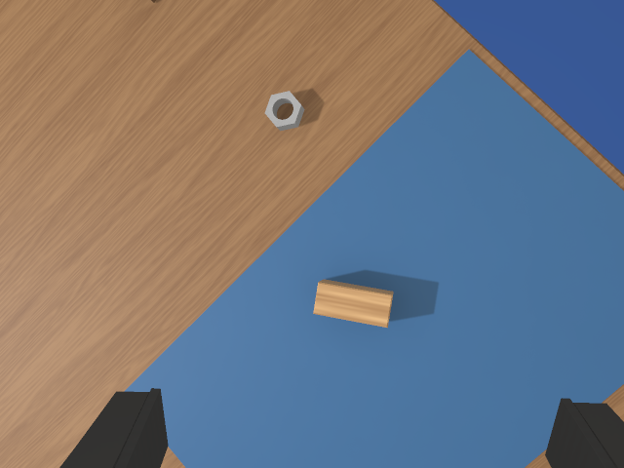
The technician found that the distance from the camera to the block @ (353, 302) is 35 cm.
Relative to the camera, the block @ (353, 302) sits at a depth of 35 cm.
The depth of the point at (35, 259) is 43 cm.
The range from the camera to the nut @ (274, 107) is 38.4 cm.
